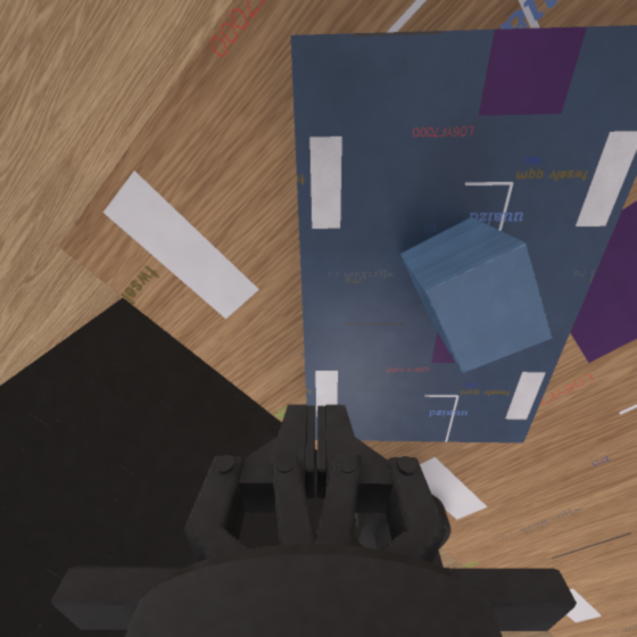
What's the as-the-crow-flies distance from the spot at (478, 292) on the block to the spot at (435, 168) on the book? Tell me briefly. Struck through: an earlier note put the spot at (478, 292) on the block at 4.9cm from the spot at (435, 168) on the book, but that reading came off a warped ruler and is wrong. Approximately 6.4cm.
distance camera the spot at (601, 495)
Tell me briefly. Somewhere near 29.6cm.
